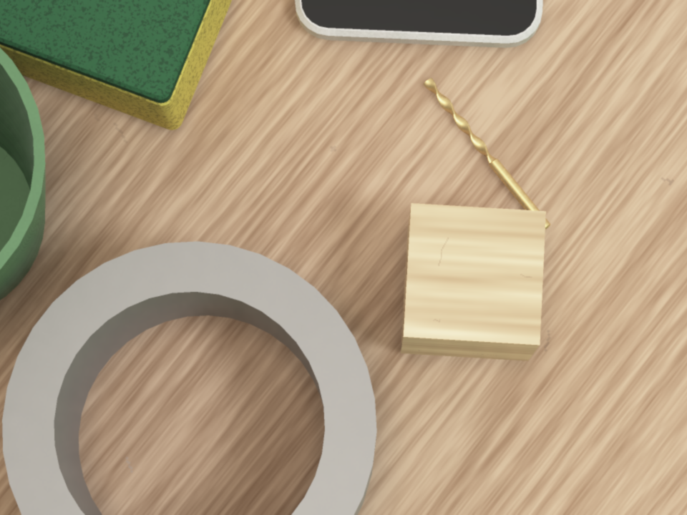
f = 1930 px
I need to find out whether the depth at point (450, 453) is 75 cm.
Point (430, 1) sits 60 cm from the camera.
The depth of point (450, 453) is 59 cm.
